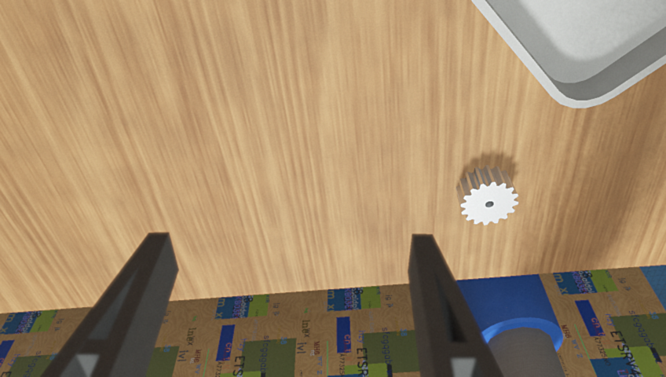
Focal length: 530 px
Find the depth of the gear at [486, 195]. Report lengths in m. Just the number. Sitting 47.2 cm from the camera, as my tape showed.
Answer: 0.472
